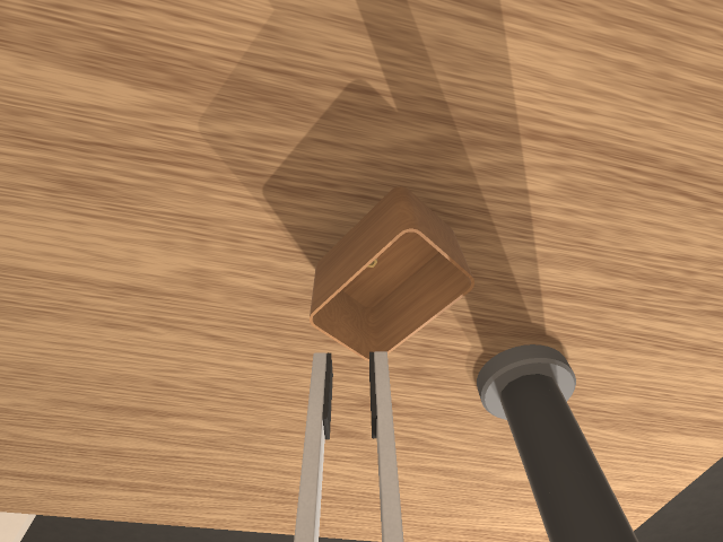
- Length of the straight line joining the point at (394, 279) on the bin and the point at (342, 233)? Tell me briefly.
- Roughly 5.9 centimetres.
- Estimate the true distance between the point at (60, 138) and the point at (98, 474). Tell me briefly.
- Close to 41 centimetres.
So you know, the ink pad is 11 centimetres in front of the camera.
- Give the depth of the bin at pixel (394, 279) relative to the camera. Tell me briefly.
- About 34.2 centimetres from the camera.
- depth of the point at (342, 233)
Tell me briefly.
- It's 32 centimetres away.
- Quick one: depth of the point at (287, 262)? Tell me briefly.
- 33.4 centimetres or so.
